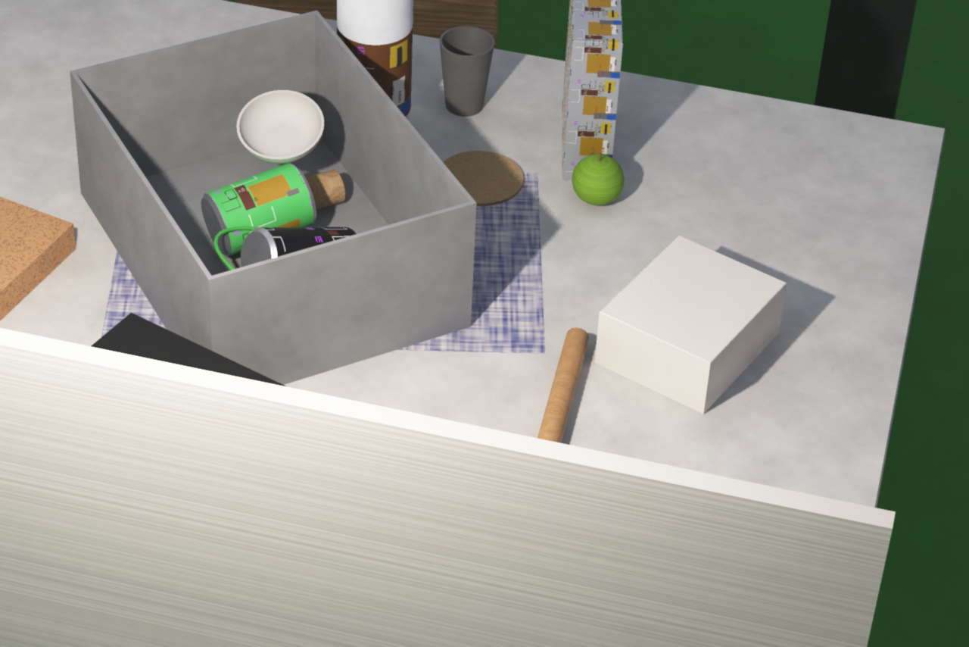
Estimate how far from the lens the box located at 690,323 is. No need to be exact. Roughly 2.5 meters.
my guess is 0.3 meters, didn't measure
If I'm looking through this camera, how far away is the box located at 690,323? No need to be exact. Roughly 2.5 meters.
